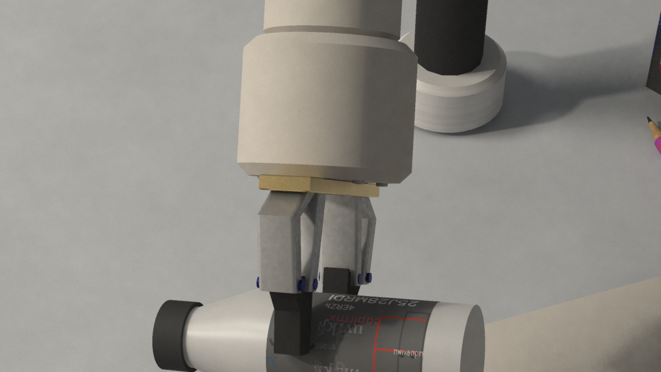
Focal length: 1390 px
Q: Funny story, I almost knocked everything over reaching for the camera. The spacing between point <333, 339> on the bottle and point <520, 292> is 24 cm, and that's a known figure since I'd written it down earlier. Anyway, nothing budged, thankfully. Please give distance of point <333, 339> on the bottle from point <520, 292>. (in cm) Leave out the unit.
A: 24
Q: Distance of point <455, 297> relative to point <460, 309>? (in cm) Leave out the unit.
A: 21
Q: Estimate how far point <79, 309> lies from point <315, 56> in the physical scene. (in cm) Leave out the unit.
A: 29
